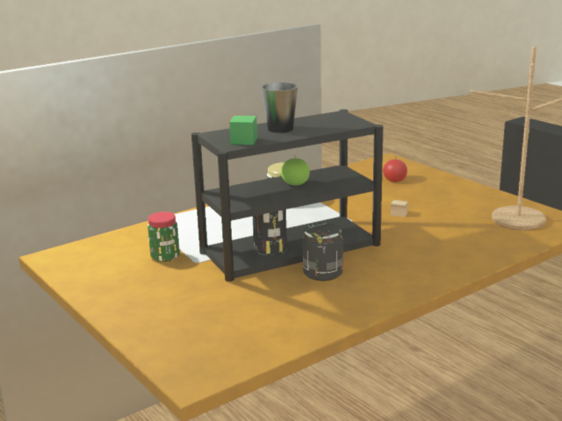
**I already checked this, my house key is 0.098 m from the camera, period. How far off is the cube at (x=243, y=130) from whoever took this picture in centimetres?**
Around 162 cm.

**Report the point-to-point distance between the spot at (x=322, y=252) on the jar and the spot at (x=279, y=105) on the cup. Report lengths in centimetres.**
Around 32 cm.

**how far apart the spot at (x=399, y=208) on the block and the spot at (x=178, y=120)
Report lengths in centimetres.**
Around 75 cm.

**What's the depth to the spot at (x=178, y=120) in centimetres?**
Around 237 cm.

